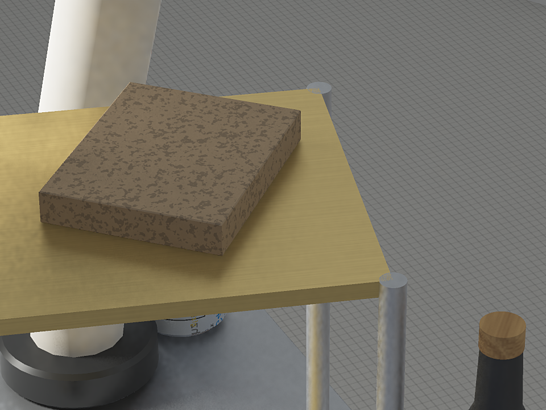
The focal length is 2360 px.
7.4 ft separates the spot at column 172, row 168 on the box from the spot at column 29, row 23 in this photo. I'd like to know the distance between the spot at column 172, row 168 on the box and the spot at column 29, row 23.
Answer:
7.4 ft.
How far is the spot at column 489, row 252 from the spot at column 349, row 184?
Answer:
About 5.5 ft.
